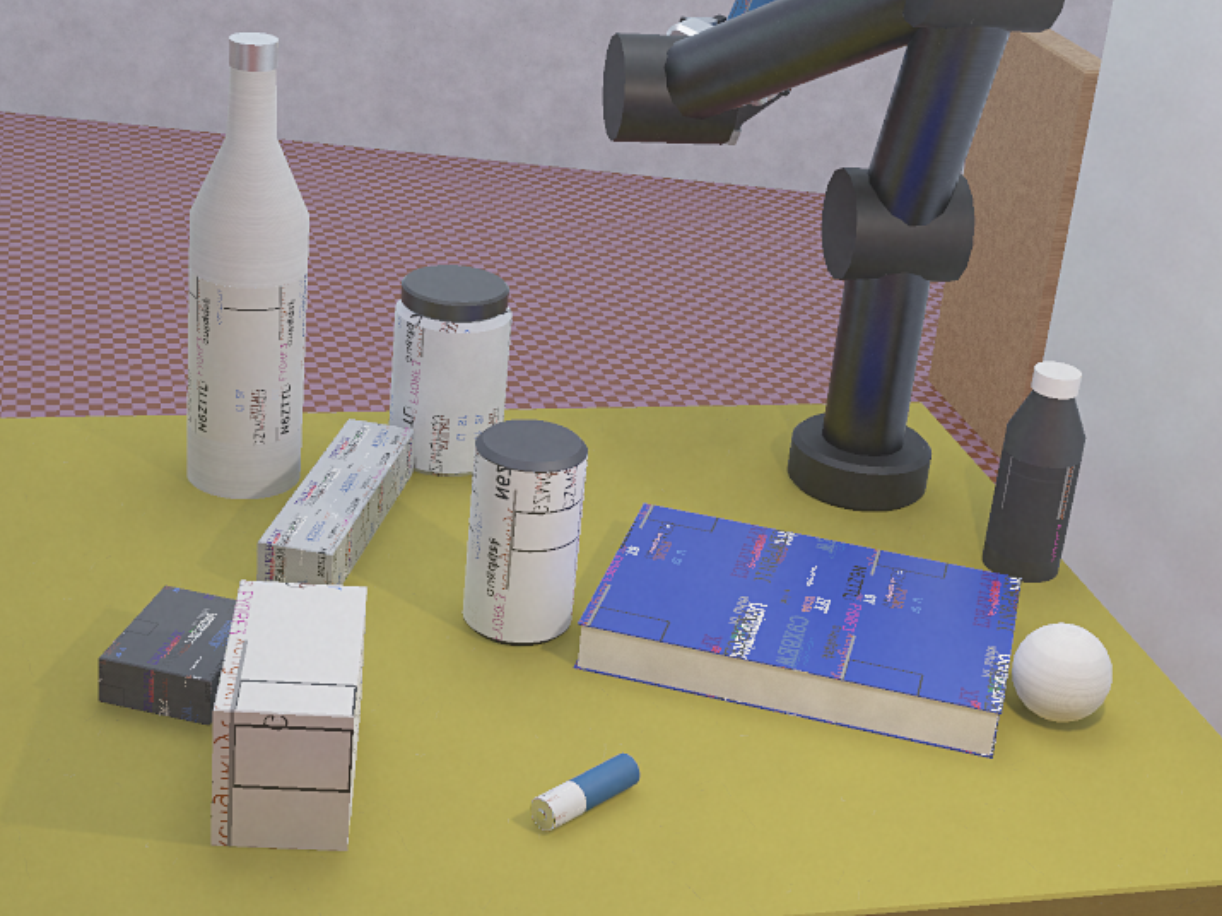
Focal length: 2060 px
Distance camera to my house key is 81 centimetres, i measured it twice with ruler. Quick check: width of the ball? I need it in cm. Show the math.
Distance ~ 117.9 cm
Edges: (1027, 637), (1096, 706)
Span in pixels = sqrt((1096 - 1027)**2 + (706 - 637)**2) = 98 px
Physical span = distance * span in pixels / focal length = 117.9 * 98 / 2060 = 5.6 cm
